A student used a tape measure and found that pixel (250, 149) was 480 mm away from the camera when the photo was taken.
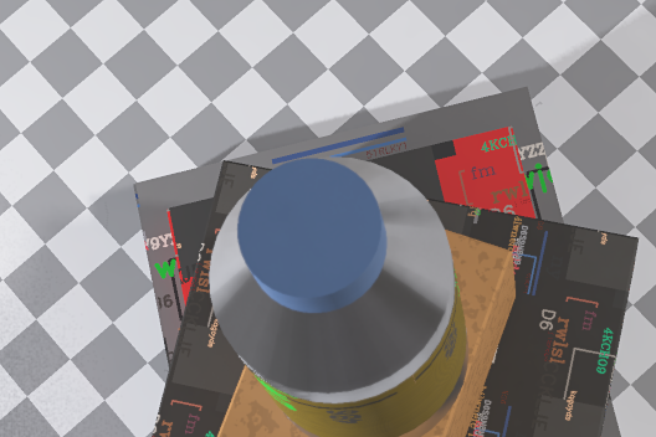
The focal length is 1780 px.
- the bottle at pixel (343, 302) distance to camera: 283 mm
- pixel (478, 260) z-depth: 368 mm
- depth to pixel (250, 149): 480 mm
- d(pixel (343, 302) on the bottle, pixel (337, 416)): 43 mm
